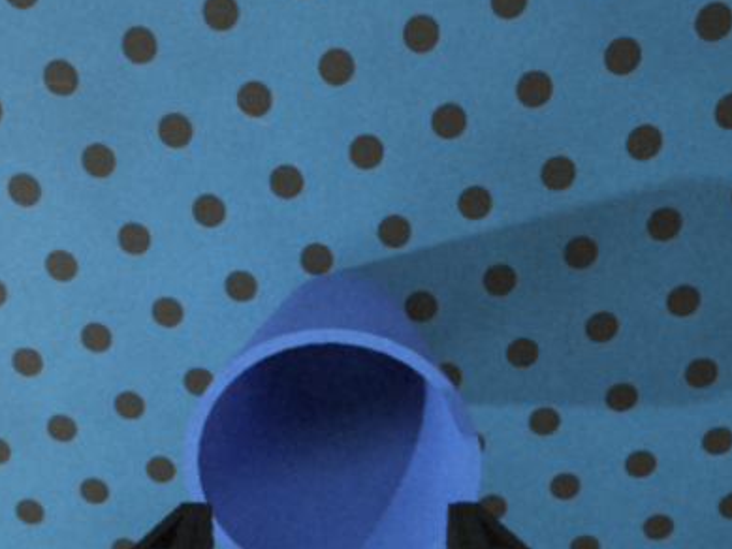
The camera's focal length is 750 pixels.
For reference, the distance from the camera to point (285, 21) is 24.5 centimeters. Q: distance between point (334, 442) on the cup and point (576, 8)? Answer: Roughly 16.1 centimeters
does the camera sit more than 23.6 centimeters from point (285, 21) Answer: Yes
